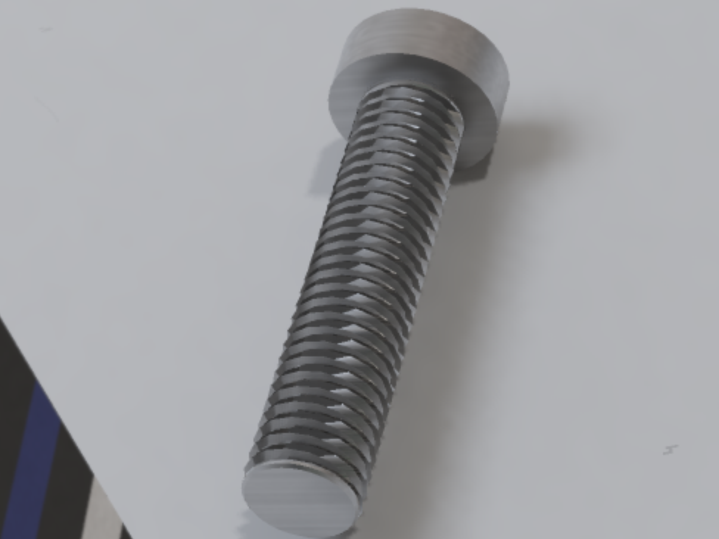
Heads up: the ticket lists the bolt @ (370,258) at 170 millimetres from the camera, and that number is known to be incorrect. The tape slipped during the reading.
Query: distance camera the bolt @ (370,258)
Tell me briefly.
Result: Estimated at 359 millimetres.
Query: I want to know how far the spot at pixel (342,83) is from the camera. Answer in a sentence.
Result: It's roughly 383 millimetres from the lens.
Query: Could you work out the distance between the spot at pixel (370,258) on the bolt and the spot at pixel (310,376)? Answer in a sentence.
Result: The distance is about 21 millimetres.
